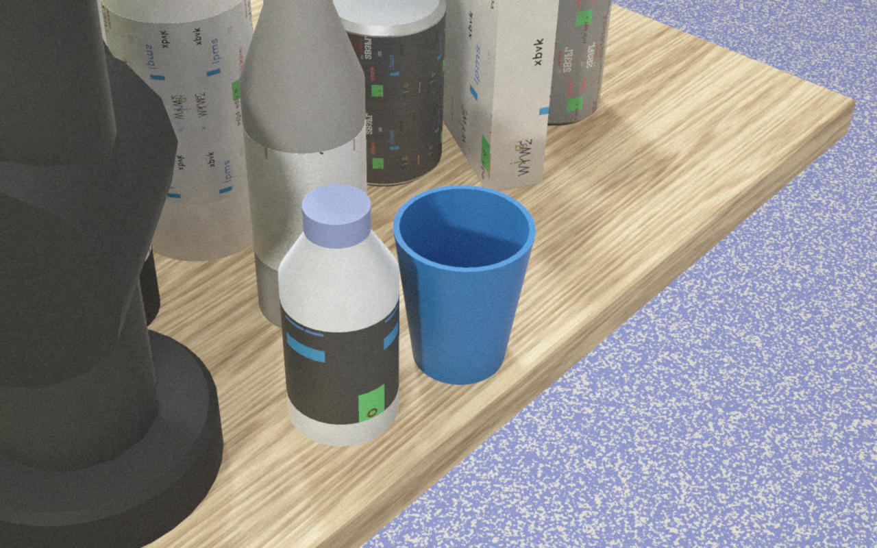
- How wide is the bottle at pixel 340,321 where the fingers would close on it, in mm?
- Maybe 53 millimetres.
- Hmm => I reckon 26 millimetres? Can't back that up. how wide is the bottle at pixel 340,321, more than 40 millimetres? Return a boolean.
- True
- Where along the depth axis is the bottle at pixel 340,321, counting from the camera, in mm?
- That's 550 millimetres.
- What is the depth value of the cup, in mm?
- About 588 millimetres from the camera.
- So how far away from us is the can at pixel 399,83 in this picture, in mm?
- Around 718 millimetres.
